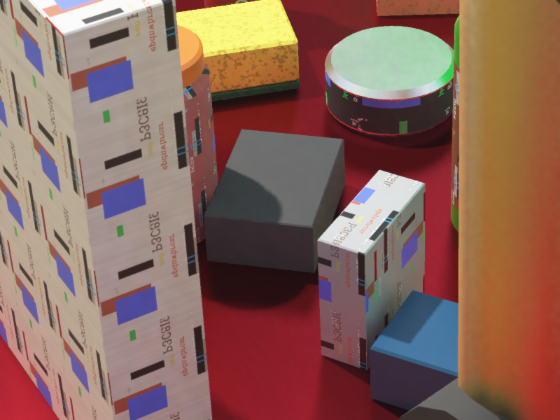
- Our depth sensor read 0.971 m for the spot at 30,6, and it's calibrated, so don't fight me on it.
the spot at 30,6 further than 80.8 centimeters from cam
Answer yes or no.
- yes
